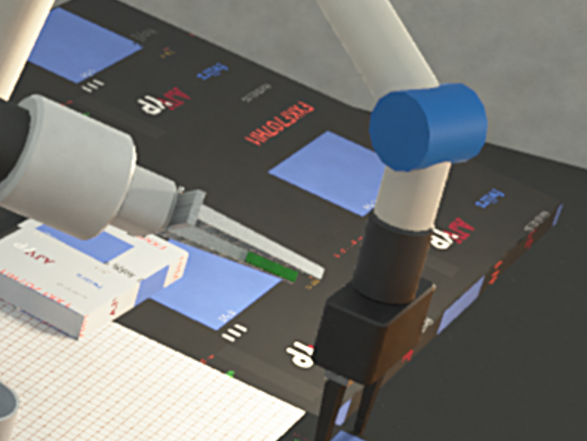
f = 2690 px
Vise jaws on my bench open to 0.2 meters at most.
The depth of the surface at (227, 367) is 2.38 meters.
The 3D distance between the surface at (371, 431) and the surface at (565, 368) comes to 0.51 meters.
